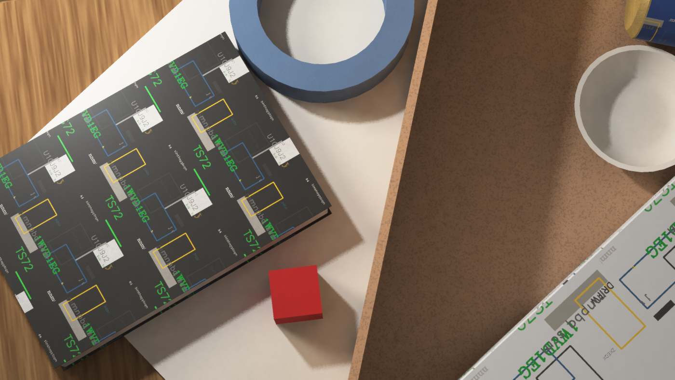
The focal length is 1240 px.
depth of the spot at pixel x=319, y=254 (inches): 28.3
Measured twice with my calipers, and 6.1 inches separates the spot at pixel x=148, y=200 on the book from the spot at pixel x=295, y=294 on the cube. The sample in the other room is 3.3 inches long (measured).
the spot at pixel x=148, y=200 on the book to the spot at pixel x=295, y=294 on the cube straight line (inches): 6.1
